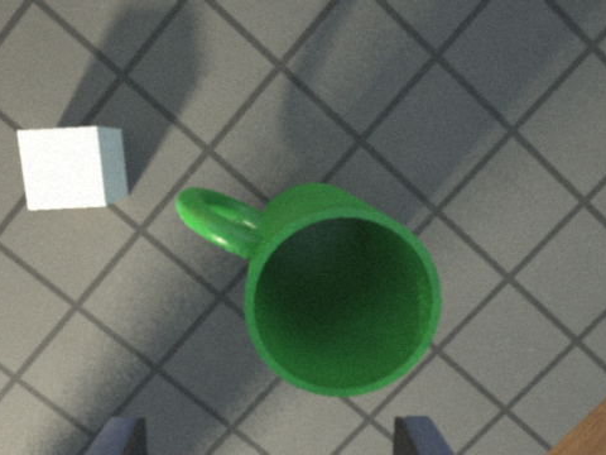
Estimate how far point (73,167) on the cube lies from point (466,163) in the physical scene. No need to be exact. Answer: 20 centimeters
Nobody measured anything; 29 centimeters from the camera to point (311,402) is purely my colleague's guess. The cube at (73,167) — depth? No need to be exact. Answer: 20 centimeters
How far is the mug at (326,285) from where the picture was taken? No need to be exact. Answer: 25 centimeters
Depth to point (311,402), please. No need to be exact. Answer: 27 centimeters
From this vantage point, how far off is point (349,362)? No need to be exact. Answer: 18 centimeters
